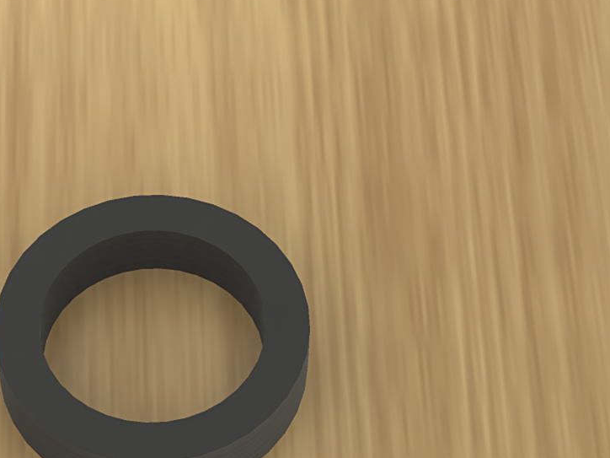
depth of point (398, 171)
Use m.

About 0.935 metres.

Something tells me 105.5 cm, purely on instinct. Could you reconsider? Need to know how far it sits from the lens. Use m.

About 0.935 metres.

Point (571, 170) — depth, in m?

About 0.938 metres.

